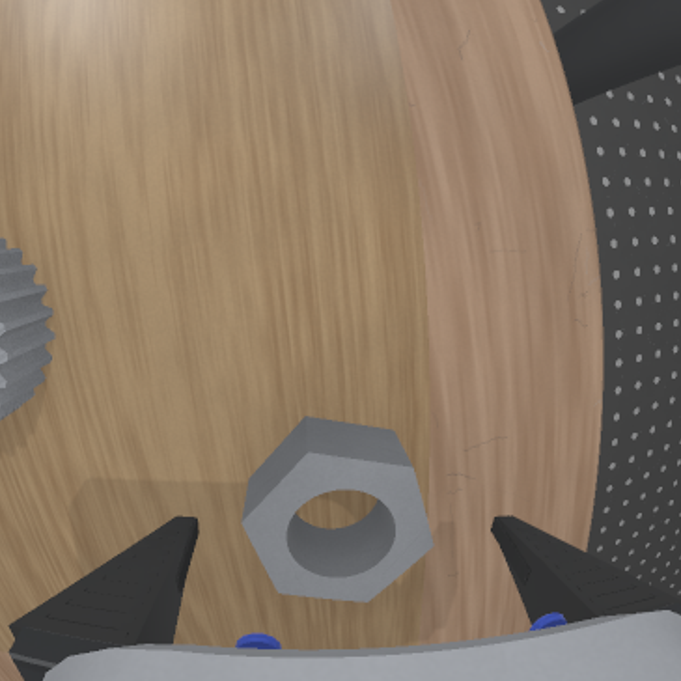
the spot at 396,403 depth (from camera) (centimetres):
10.9
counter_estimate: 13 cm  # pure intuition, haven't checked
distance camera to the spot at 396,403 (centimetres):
10.9
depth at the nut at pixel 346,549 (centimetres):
10.5
